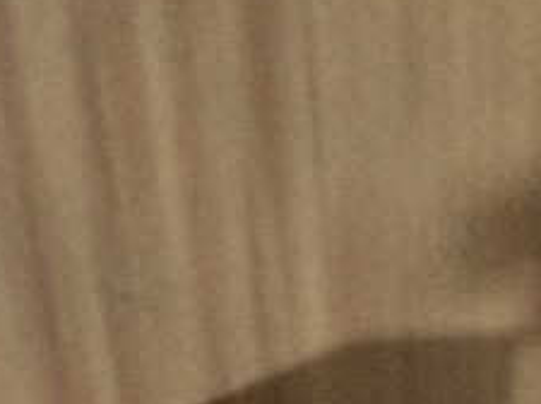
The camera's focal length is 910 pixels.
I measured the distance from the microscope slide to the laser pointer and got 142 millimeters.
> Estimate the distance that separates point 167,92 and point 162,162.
Around 8 millimeters
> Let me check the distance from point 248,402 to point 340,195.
Around 30 millimeters
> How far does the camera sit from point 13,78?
Around 100 millimeters
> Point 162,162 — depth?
Around 107 millimeters
